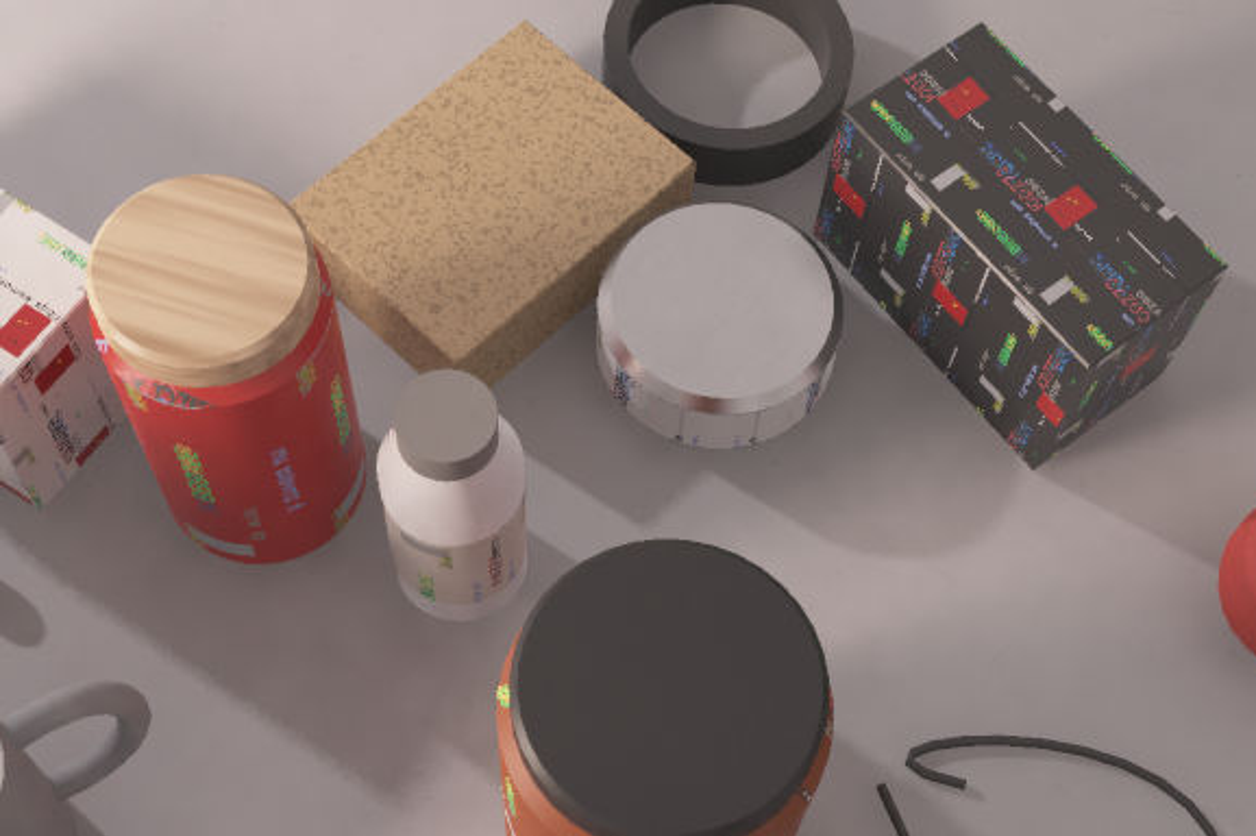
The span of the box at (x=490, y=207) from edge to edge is 12.1 centimeters.
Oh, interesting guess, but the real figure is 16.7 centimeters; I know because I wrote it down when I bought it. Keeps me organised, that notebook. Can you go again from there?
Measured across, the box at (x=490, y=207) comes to 16.7 centimeters.
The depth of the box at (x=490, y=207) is 91 centimeters.
